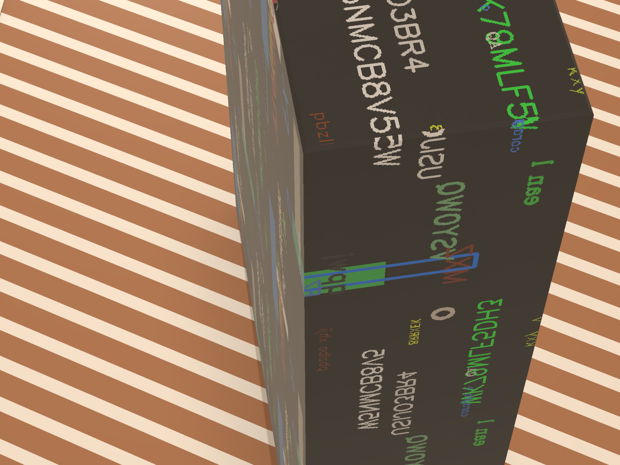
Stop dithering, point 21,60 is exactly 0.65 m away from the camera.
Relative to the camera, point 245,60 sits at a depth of 0.409 m.
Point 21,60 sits 0.65 m from the camera.
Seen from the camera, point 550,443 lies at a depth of 0.55 m.
